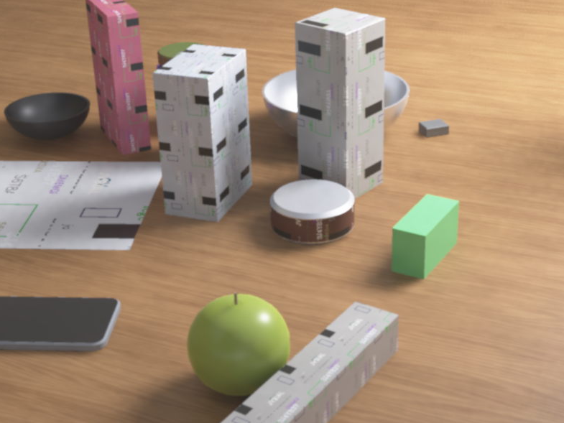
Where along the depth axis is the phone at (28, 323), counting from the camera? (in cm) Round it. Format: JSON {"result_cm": 90}
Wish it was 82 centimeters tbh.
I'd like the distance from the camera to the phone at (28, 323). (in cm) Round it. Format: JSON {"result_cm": 90}
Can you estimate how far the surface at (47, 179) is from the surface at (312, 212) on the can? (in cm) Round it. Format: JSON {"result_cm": 34}
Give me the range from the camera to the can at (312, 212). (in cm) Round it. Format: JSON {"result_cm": 101}
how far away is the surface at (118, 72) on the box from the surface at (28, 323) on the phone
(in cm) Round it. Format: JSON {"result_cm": 39}
